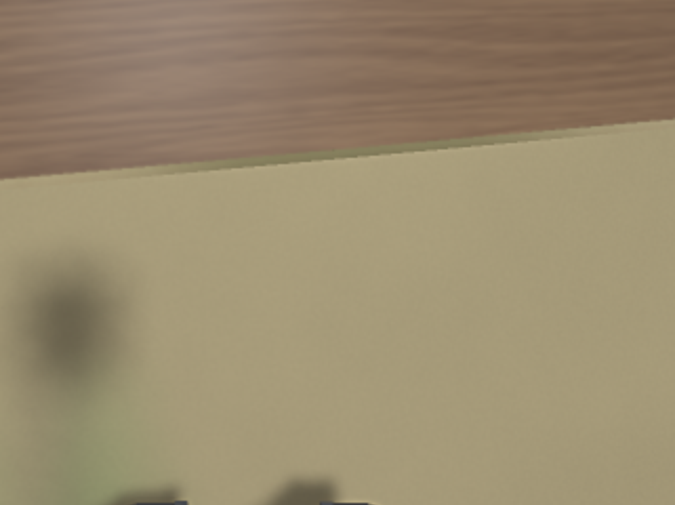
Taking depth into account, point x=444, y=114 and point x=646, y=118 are 27 cm apart.
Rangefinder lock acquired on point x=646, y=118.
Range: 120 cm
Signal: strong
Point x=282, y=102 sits 107 cm from the camera.
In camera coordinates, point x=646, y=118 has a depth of 120 cm.
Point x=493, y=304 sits 17 cm from the camera.
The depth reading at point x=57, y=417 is 14 cm.
